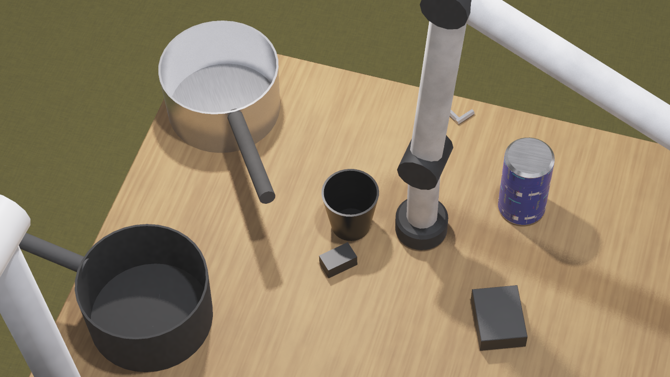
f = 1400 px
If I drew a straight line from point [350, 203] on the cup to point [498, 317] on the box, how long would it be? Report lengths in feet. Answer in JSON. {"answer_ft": 0.9}
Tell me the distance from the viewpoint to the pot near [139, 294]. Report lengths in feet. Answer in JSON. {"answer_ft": 6.1}
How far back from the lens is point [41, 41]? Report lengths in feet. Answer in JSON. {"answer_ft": 9.7}
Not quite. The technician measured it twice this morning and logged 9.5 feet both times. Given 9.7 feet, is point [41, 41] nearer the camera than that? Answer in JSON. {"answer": true}
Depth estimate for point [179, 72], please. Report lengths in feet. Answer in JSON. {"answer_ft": 6.6}
